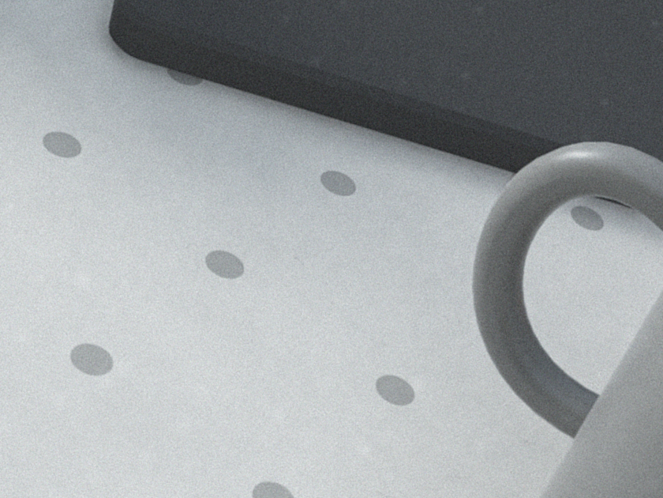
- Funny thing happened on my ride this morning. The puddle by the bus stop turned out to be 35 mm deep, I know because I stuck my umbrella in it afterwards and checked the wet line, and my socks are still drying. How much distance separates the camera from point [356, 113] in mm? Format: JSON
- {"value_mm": 485}
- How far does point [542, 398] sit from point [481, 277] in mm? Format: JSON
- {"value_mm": 27}
